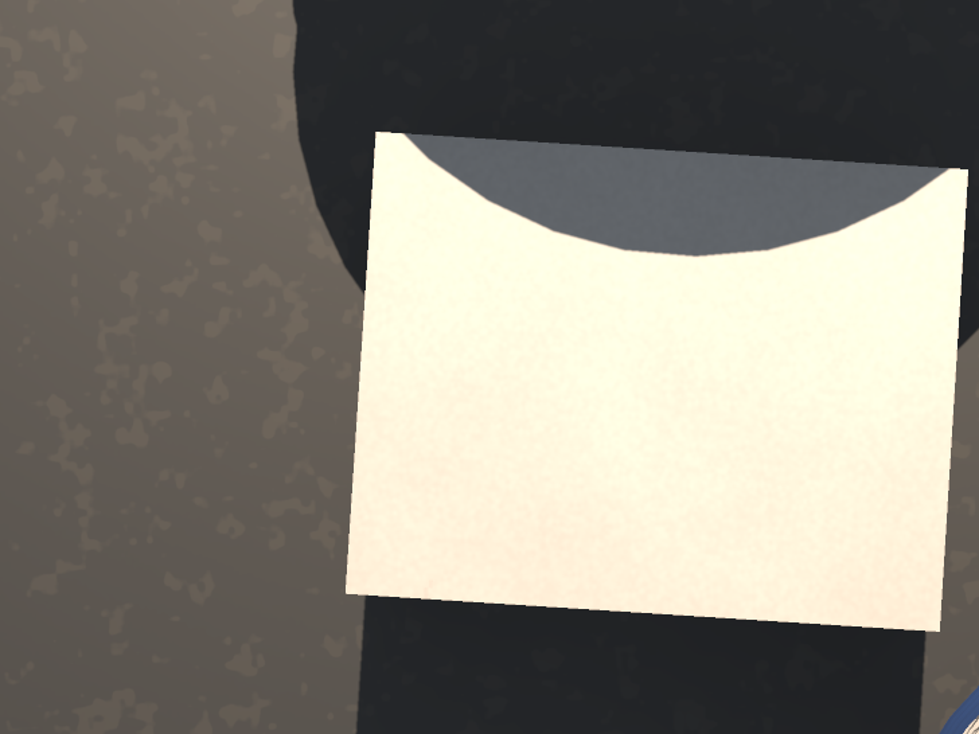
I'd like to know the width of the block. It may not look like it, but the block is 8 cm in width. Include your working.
Real span = 8.0 cm, as given
So the width is 8.0 cm.
